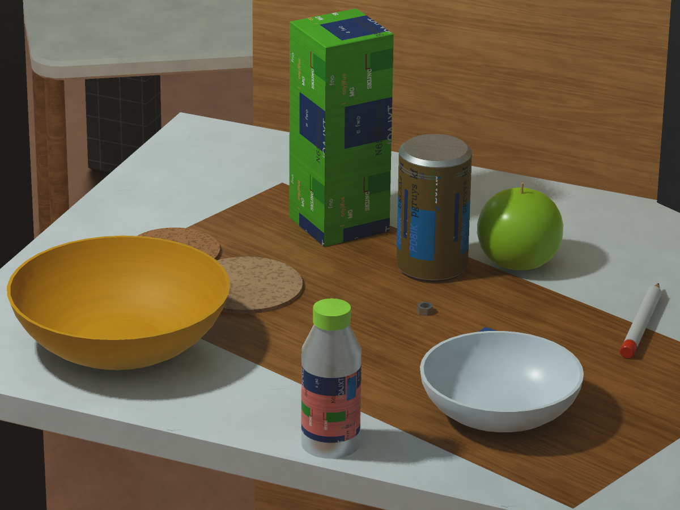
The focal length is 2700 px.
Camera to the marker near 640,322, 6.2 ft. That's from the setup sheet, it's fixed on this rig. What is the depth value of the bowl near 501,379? 6 ft.
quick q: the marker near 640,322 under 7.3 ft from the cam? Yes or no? Yes.
